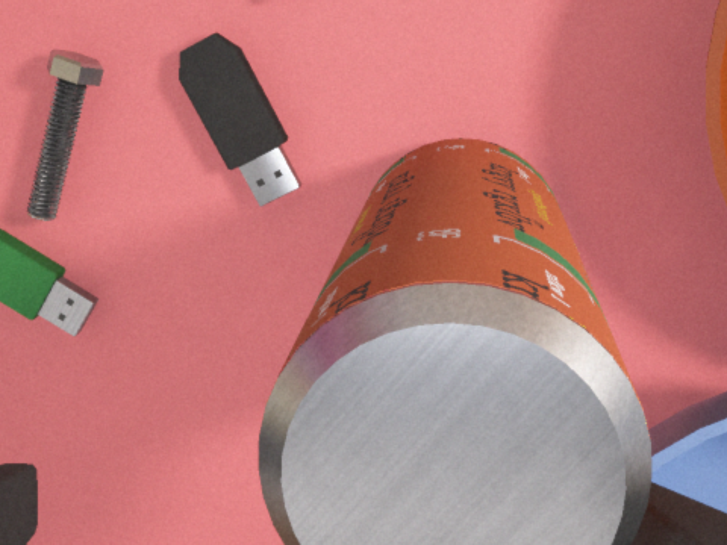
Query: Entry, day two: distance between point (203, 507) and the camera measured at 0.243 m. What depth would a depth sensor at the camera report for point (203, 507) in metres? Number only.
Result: 0.243
